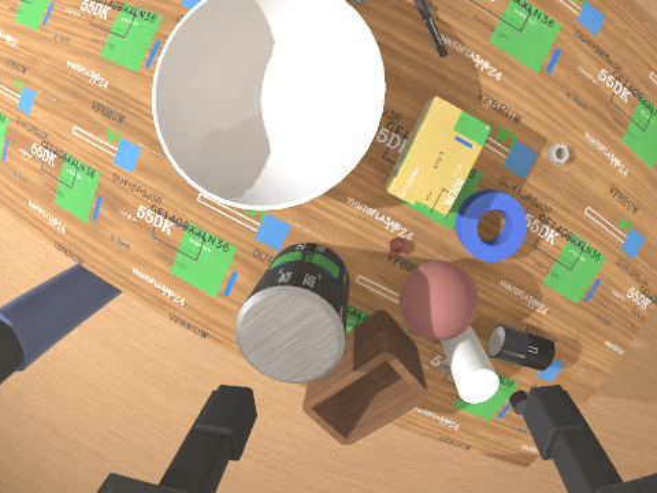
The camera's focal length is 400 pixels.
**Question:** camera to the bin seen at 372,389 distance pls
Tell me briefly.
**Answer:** 355 millimetres from the camera.

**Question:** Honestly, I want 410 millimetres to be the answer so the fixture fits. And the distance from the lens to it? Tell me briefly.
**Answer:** 355 millimetres or so.

